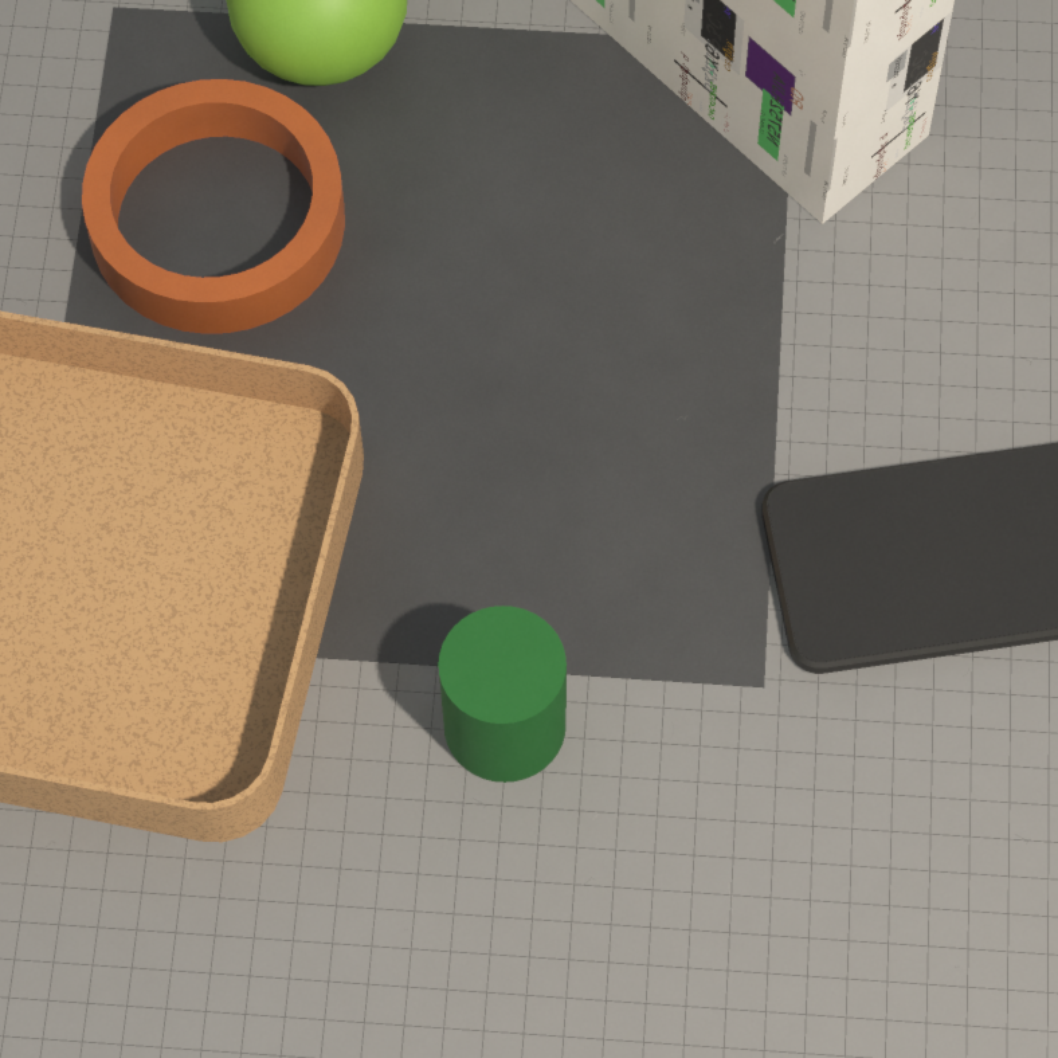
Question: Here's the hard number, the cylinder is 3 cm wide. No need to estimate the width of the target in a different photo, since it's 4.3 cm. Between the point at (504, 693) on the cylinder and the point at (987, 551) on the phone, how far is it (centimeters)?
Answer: 13.8 centimetres

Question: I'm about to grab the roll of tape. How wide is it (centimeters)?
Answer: 6.9 centimetres

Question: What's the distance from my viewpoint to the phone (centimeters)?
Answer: 82.9 centimetres

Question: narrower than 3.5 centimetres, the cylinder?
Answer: yep

